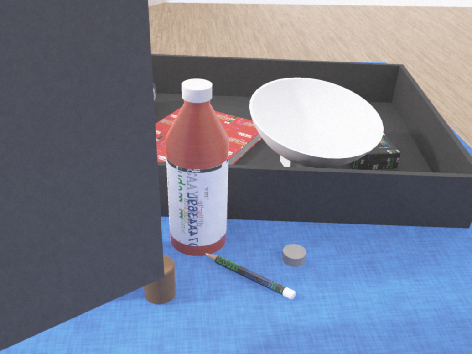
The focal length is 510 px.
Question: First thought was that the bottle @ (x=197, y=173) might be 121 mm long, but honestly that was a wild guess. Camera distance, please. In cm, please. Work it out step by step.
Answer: Physical span ≈ 19.8 cm
Endpoints: (197, 79), (197, 256)
Span in pixels = 256 − 79 = 177 px
Depth = focal length × physical span ÷ span in pixels = 510 × 19.8 ÷ 177 = 57.1 cm
